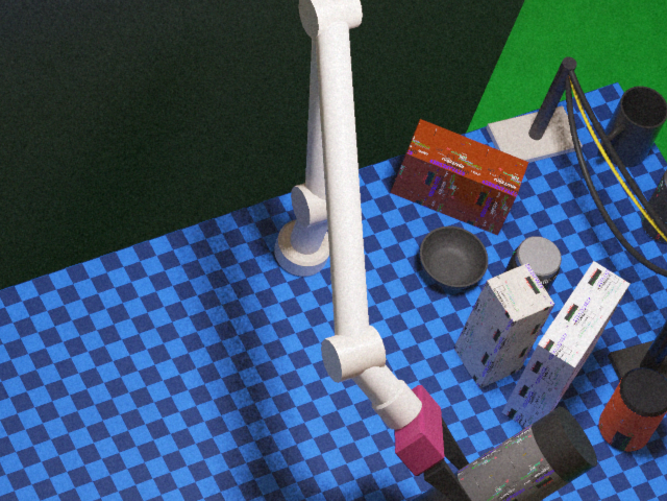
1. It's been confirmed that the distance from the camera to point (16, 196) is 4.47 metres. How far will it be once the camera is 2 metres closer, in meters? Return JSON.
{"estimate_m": 2.47}
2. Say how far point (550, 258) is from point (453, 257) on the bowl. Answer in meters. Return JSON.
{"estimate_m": 0.18}
